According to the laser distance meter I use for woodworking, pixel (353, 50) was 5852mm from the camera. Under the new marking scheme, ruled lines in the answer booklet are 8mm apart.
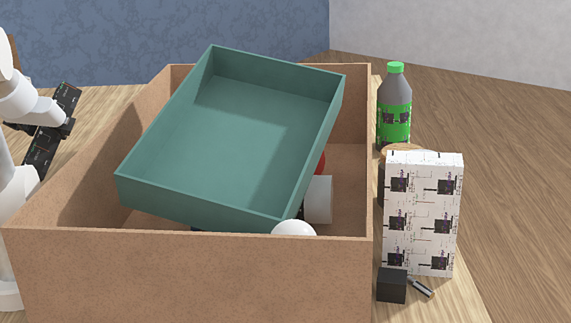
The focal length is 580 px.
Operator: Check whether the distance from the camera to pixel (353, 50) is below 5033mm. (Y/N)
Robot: N
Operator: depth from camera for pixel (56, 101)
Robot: Approx. 1298mm
